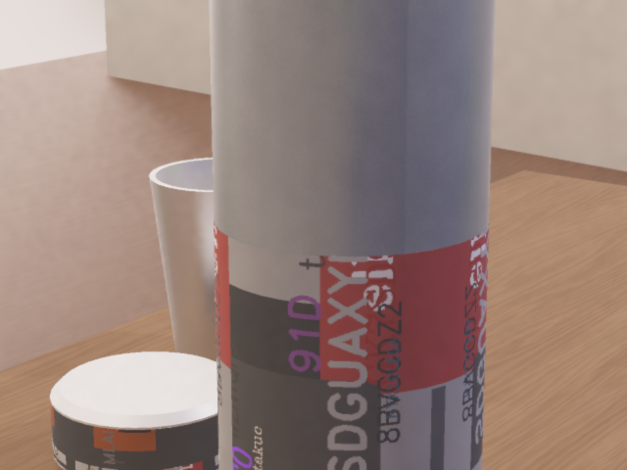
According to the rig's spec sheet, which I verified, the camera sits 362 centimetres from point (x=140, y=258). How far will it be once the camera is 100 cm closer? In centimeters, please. That would be 262 cm.
